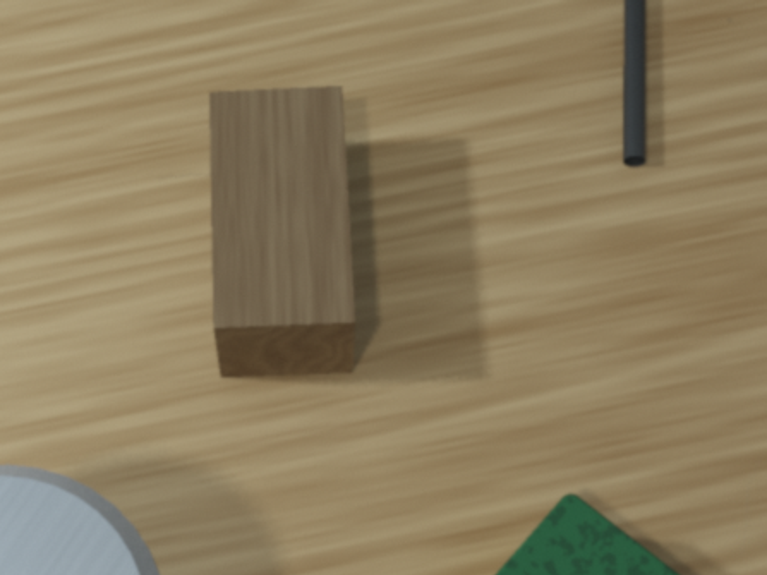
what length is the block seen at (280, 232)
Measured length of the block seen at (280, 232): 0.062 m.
0.062 m

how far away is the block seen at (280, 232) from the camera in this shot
0.345 m

